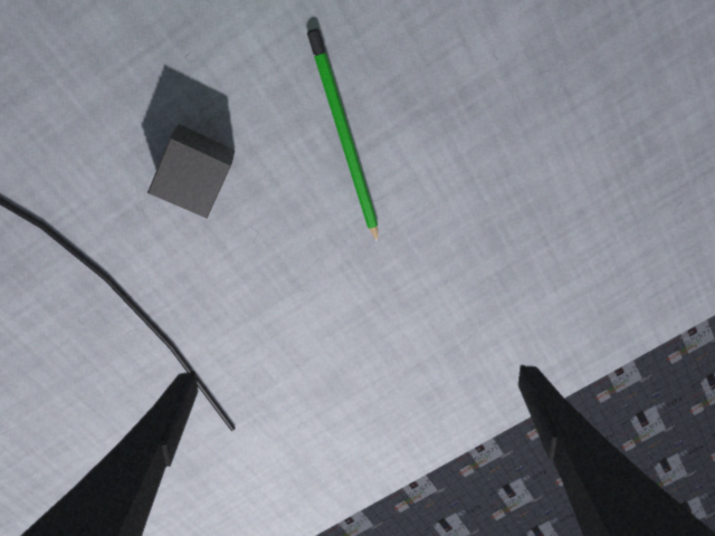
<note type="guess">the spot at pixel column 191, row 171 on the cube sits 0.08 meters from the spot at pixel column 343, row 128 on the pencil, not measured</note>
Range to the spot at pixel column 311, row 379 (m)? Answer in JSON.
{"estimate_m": 0.425}

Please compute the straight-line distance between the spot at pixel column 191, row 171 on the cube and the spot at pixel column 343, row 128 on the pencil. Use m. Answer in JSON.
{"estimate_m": 0.09}

